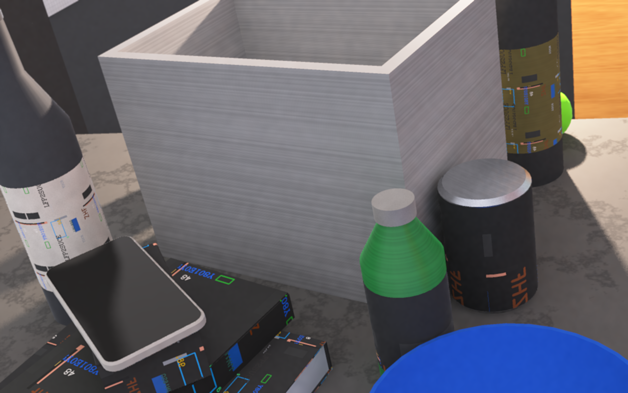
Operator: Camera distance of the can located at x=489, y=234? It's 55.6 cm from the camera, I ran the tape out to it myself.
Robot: 55.6 cm.
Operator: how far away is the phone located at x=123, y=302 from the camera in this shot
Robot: Around 52 cm.
